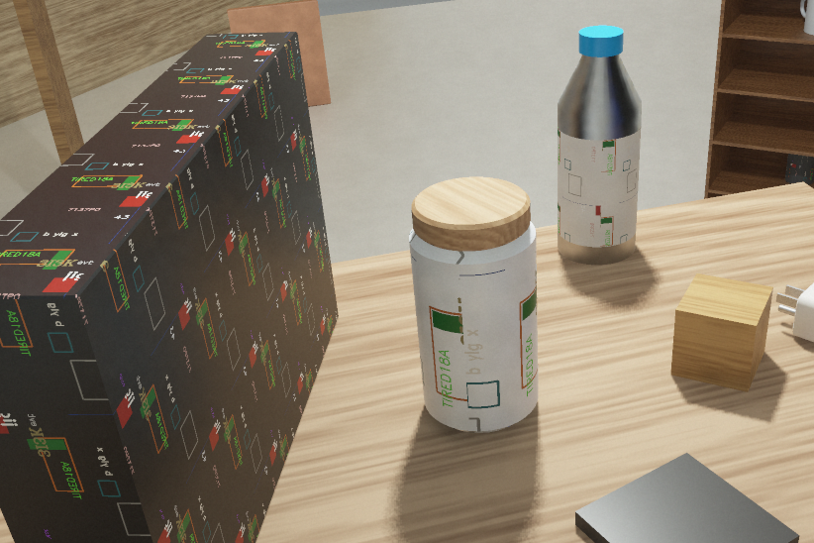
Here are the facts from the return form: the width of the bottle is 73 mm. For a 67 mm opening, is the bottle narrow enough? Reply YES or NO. NO
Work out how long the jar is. The longest visible dimension of the jar is 183 mm.
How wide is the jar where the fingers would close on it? The width of the jar is 84 mm.
